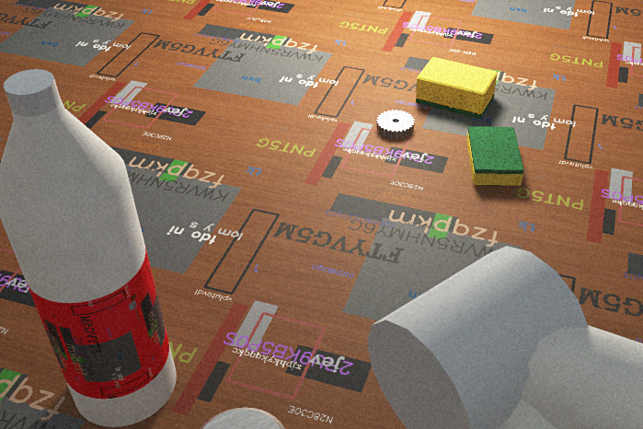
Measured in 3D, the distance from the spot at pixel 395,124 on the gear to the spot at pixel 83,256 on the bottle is 0.52 meters.
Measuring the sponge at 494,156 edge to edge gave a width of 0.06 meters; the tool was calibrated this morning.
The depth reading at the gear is 0.98 meters.
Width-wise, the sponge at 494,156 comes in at 0.06 meters.
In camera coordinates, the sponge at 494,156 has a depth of 0.91 meters.
